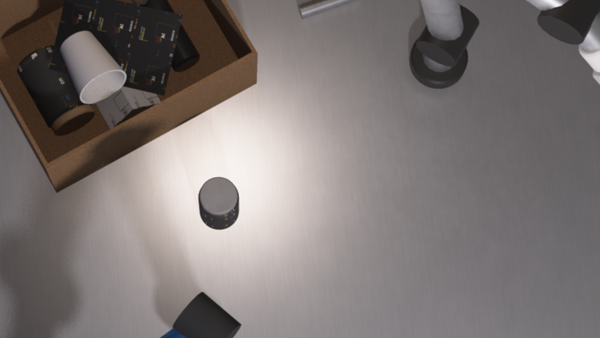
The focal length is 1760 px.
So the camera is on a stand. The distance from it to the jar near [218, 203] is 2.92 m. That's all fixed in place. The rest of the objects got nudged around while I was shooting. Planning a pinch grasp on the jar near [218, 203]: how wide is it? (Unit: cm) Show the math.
Depth = 292.0 cm (given)
Edges: (199, 204), (238, 202)
Apparent size = sqrt((238 - 199)^2 + (204 - 202)^2) = 39 px
Real size = depth * apparent size / focal length = 292.0 * 39 / 1760 = 6.5 cm
